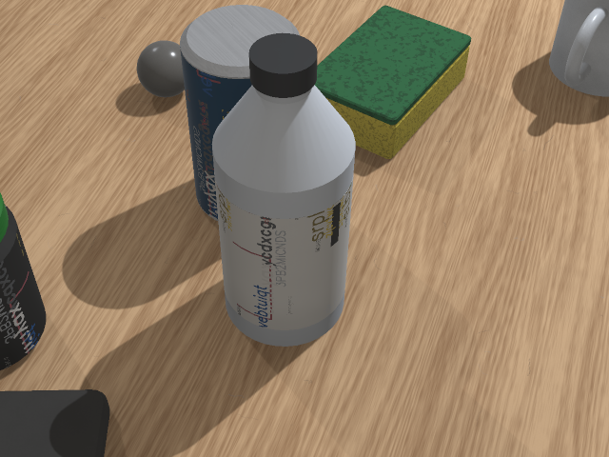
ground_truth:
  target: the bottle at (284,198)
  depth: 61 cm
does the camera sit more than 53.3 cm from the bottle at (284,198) yes
